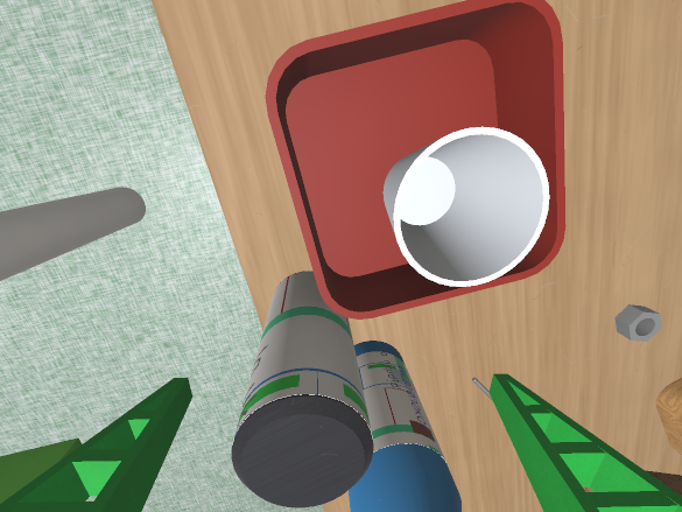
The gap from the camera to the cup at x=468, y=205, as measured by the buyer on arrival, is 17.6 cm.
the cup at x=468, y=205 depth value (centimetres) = 17.6
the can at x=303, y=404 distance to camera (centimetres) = 9.8
